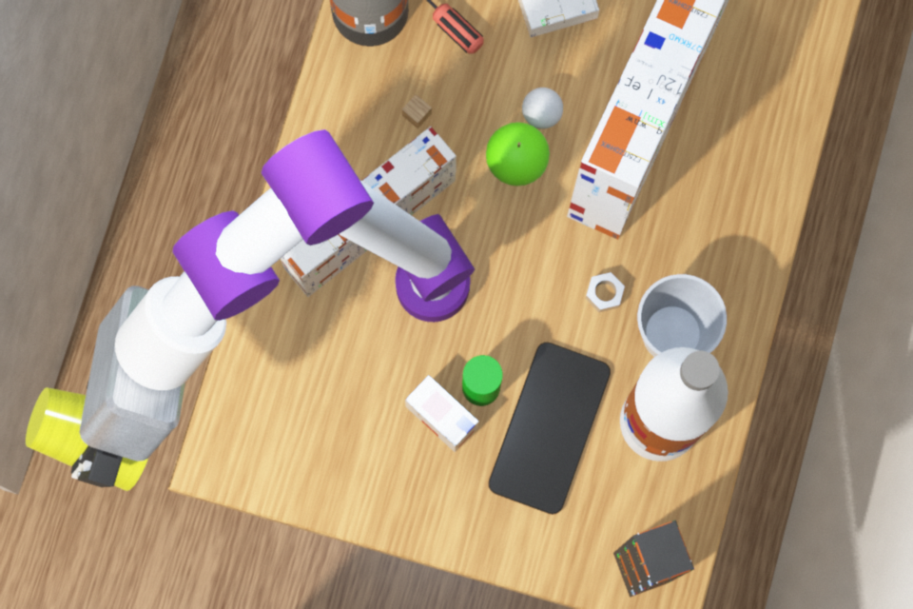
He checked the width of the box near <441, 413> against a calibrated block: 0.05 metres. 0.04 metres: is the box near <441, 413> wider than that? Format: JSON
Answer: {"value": true}
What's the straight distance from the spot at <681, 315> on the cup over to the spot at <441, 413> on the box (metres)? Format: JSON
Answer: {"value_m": 0.35}
